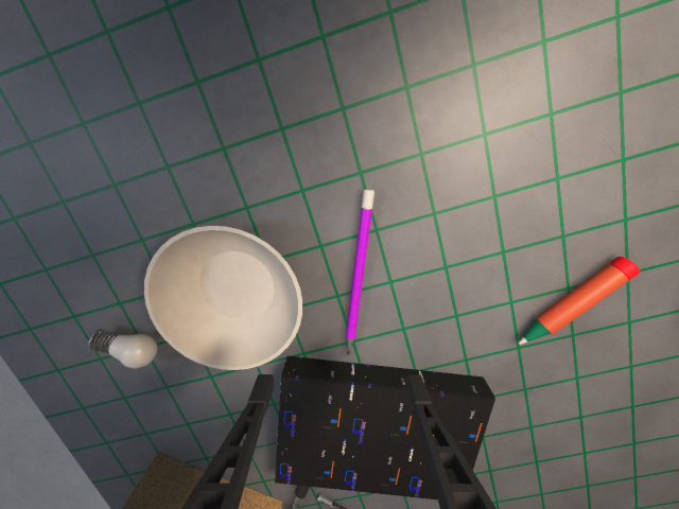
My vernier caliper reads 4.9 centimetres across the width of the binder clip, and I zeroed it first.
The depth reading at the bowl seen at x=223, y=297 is 25.9 centimetres.
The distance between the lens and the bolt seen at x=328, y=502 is 32.4 centimetres.
